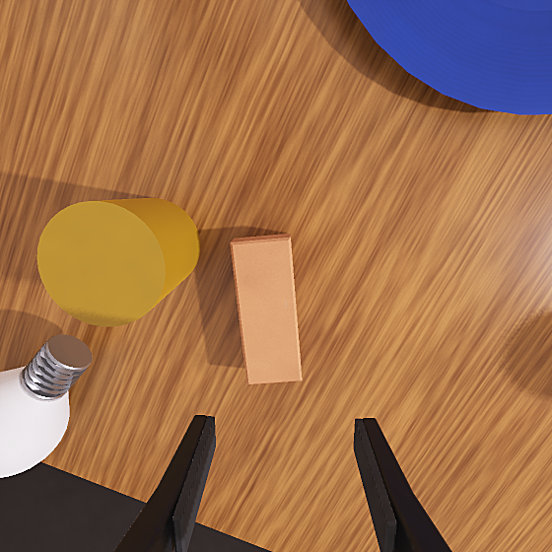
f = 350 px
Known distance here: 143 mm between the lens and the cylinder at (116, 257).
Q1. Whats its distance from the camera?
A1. It's 143 mm, as stated.

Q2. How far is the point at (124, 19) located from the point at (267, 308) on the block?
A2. I get 165 mm.

